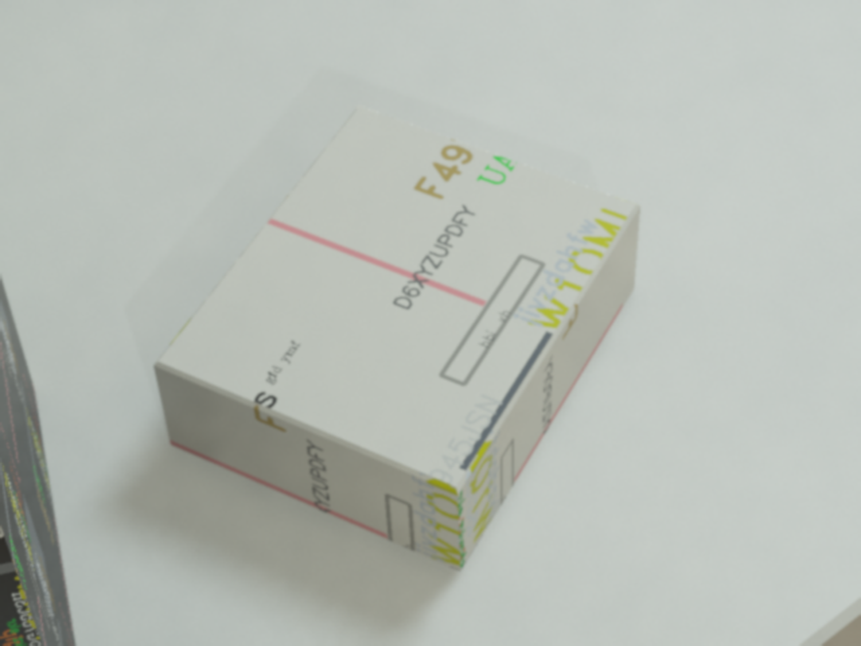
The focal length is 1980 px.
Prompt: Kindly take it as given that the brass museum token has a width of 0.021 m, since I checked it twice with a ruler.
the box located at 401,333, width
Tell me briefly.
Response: The physical width of the box located at 401,333 comes out to 0.072 m.

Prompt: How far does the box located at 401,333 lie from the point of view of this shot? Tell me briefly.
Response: The range from the camera to the box located at 401,333 is 0.394 m.

